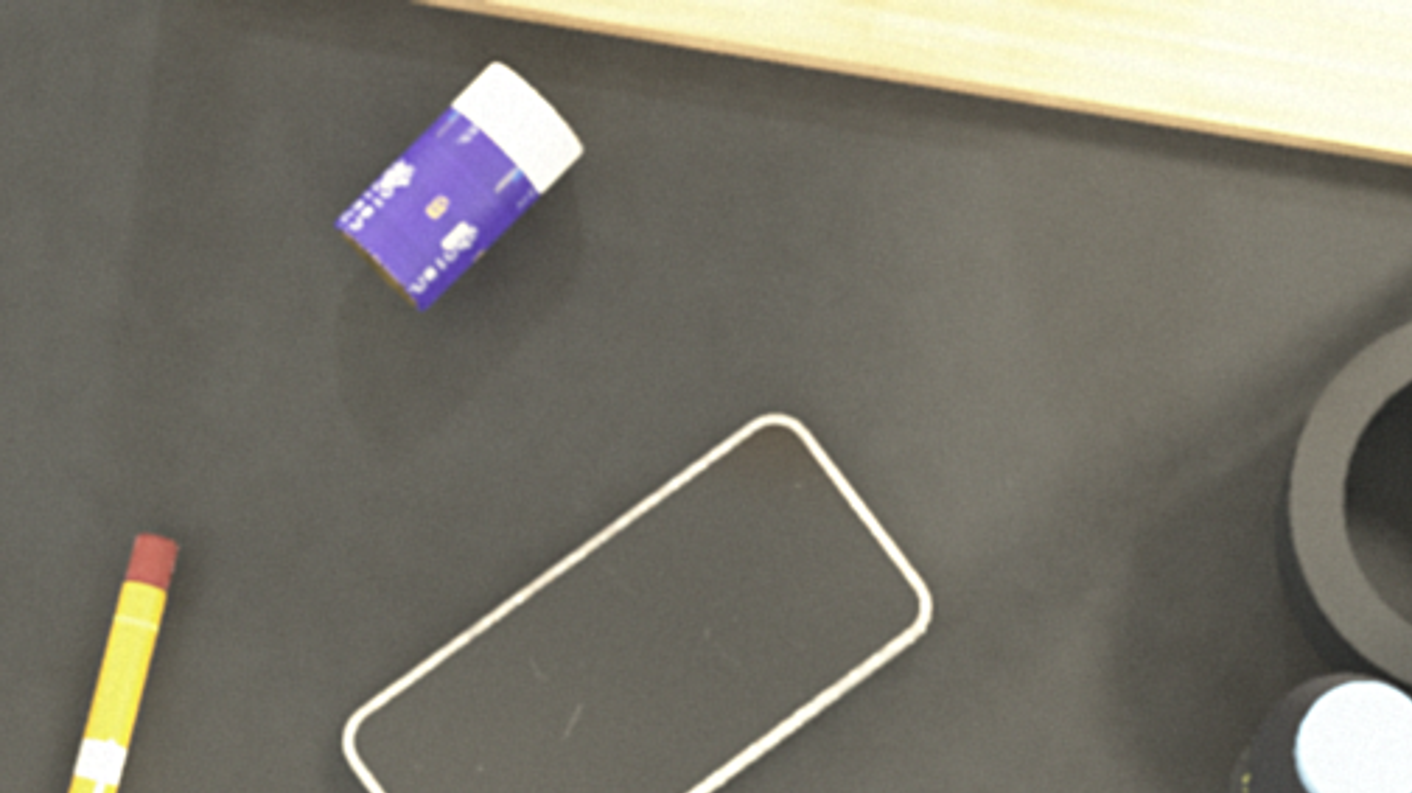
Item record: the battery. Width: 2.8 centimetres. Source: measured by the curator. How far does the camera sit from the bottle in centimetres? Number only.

86.3

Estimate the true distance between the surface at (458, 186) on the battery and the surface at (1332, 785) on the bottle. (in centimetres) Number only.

25.7

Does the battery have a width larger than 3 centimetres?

nope

